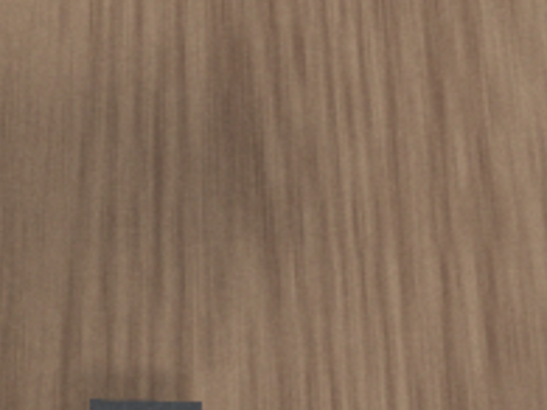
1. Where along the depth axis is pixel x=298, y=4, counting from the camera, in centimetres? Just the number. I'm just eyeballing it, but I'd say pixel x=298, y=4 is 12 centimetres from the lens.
15.4
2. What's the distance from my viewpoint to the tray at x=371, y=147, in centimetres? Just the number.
14.8
